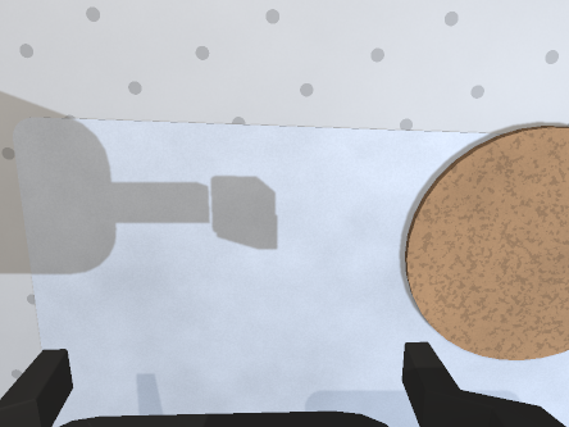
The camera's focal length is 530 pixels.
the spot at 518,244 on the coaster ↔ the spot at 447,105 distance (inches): 2.5
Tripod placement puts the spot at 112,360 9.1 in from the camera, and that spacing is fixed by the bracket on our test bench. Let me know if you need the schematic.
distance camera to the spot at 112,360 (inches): 9.1
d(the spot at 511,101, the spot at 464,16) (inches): 1.4
